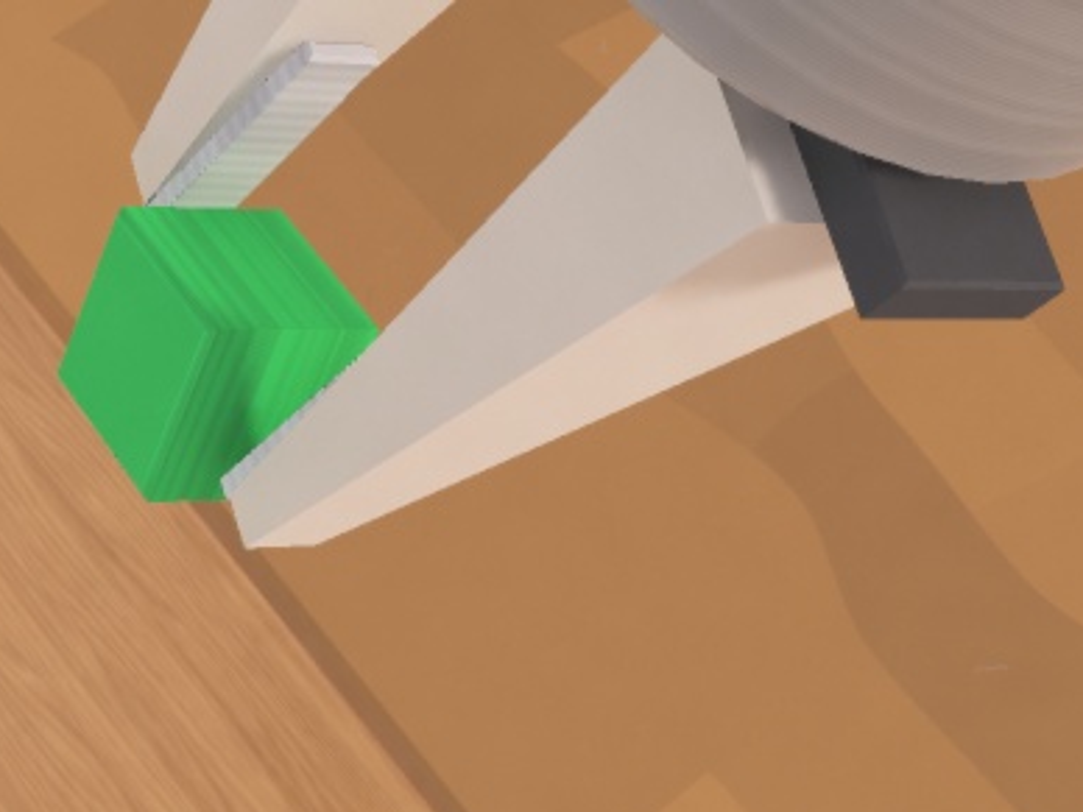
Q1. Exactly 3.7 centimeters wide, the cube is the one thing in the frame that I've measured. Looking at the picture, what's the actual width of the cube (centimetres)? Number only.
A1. 3.7

